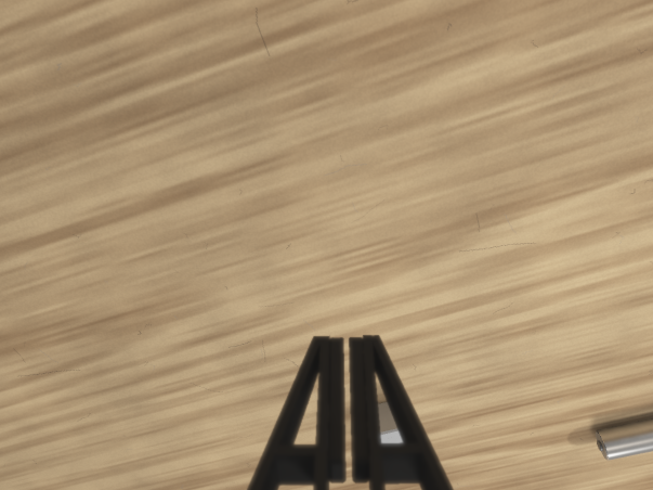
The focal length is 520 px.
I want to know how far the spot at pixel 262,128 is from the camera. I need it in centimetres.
17.4

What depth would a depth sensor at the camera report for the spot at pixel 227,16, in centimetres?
15.6

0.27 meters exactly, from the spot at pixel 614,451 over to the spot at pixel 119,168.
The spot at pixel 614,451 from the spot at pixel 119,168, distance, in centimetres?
27

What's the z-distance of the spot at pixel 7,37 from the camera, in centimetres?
17.1

